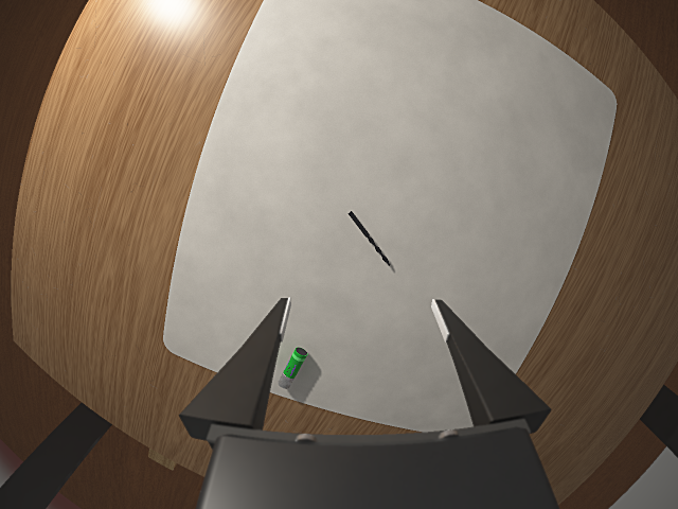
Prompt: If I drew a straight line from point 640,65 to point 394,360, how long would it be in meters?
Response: Around 0.52 m.

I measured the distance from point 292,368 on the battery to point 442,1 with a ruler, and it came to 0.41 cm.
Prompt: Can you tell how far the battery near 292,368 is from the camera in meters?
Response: 0.315 m or so.

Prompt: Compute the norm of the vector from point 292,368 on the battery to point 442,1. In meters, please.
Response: It looks closer to 0.413 m, so I'd double-check that 0.41 cm.

